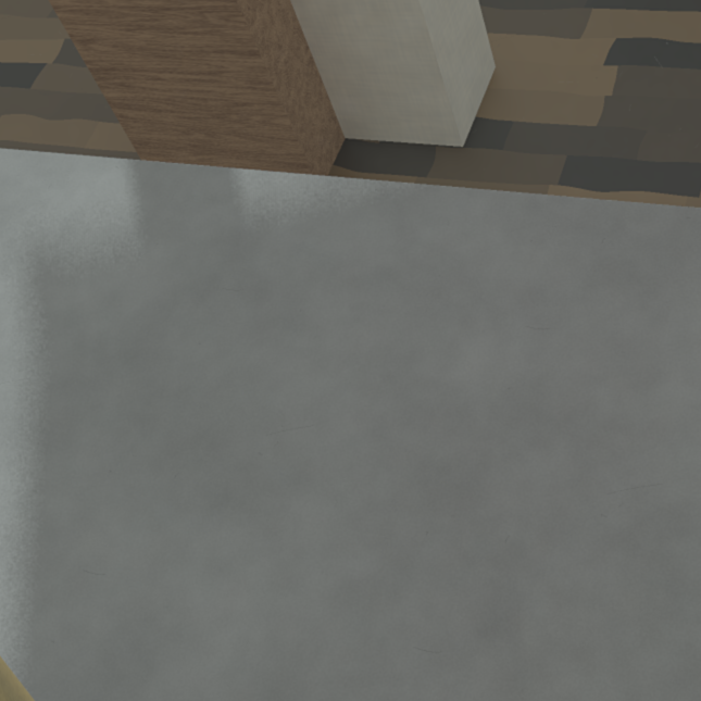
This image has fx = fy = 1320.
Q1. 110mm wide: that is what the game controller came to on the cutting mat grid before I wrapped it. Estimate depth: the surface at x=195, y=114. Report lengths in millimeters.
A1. 1881mm

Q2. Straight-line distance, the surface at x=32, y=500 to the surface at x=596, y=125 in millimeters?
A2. 1411mm

